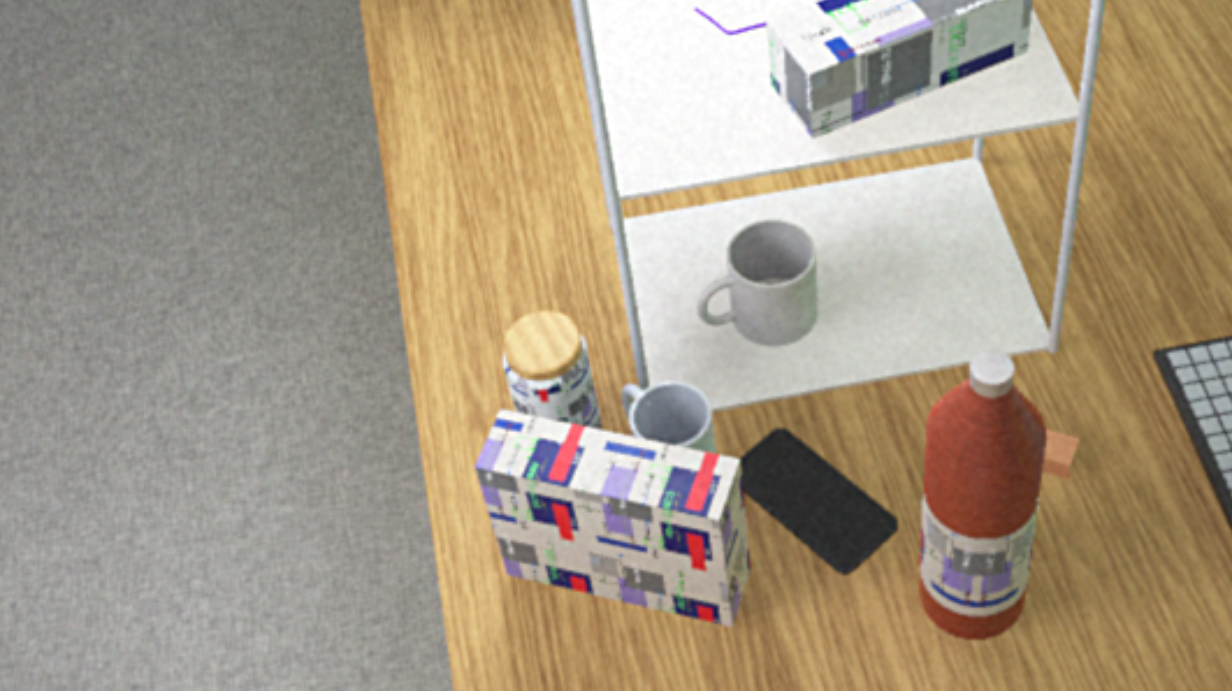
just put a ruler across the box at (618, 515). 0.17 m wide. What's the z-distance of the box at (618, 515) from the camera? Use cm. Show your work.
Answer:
Physical span ≈ 17.0 cm (as stated)
Edge pixels: (481, 484), (747, 546)
Span in pixels = sqrt((747 - 481)^2 + (546 - 484)^2) = 273 px
Focal length ≈ 1670 px
Depth = focal length * physical span / span in pixels = 1670 * 17.0 / 273 = 104.0 cm
